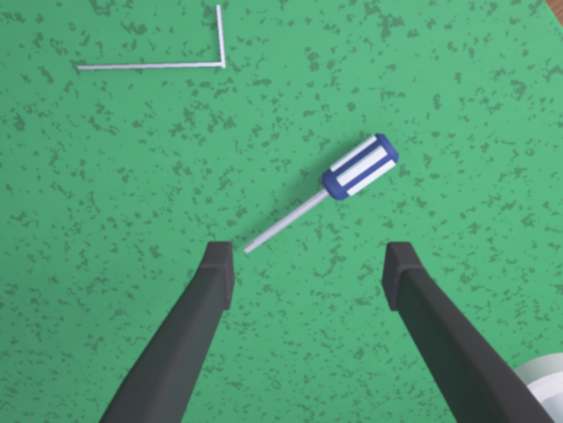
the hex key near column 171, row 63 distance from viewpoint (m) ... 0.222
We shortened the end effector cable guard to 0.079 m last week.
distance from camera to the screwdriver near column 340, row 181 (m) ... 0.23
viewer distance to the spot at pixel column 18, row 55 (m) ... 0.225
